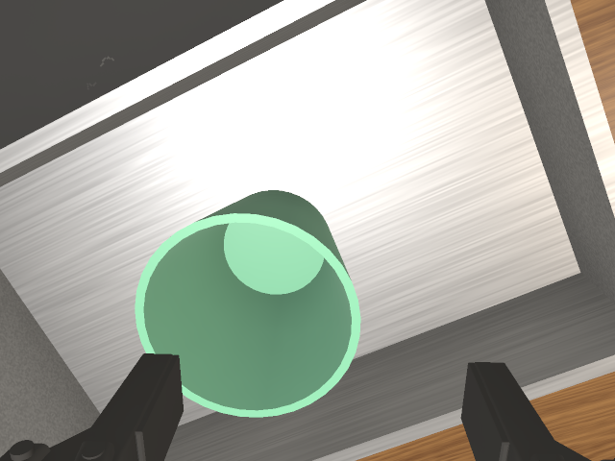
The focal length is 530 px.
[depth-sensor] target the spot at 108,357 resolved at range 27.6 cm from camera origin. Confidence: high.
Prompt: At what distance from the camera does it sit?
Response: 27.6 cm.

